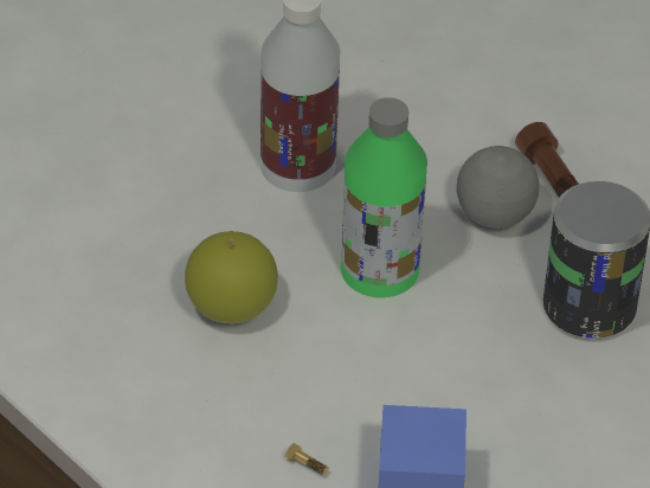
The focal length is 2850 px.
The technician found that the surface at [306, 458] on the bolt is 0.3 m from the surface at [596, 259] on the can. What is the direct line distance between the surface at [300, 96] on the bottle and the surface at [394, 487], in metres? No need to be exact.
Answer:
0.4
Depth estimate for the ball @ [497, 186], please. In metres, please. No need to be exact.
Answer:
2.6
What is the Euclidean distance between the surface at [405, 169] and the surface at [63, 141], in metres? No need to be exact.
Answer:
0.4
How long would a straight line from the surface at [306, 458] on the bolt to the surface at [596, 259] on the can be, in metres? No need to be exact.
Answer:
0.3
